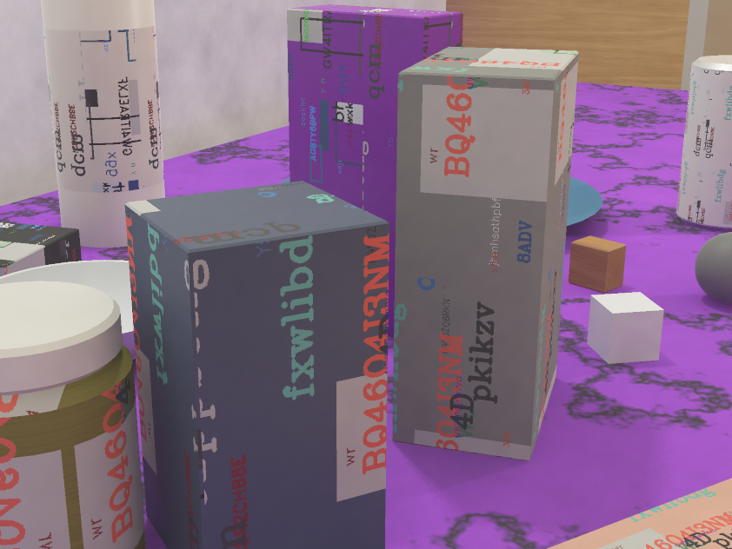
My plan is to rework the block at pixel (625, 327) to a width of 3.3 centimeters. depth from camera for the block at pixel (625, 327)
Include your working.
Real size ≈ 3.7 cm
Endpoints: (589, 325), (661, 330)
Apparent size = √((661 − 589)² + (330 − 325)²) = 72 px
Focal length ≈ 1050 px
Distance = focal length × real size / apparent size = 1050 × 3.7 / 72 = 54.0 cm
